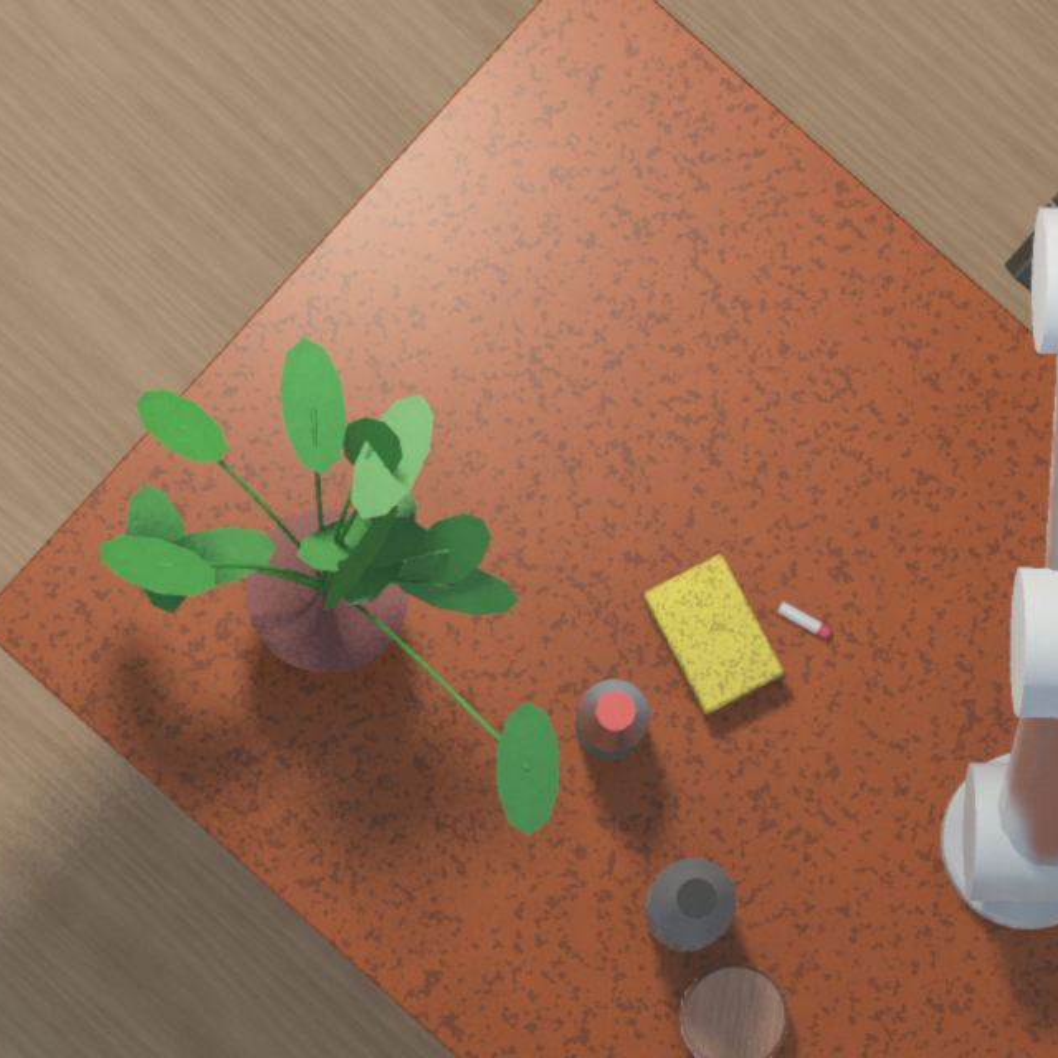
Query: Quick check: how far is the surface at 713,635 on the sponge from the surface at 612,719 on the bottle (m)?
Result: about 0.15 metres
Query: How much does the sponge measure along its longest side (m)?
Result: about 0.11 metres
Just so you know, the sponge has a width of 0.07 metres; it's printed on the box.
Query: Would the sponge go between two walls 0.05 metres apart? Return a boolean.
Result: false
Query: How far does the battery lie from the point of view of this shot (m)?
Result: about 4.57 metres
